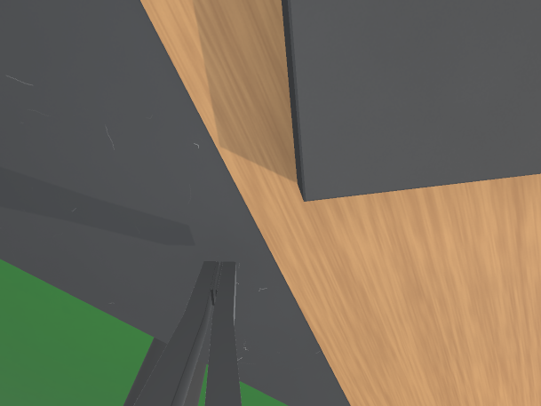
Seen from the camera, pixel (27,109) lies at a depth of 118 mm.
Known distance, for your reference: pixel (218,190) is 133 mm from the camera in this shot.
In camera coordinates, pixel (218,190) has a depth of 133 mm.
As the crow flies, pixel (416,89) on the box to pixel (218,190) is 89 mm.
